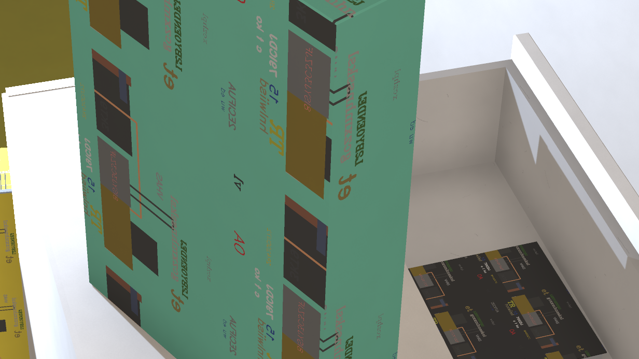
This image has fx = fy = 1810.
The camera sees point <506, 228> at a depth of 132.5 centimetres.
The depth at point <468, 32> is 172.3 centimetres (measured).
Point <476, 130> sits 135.8 centimetres from the camera.
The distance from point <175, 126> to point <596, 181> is 39.3 centimetres.
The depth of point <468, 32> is 172.3 centimetres.
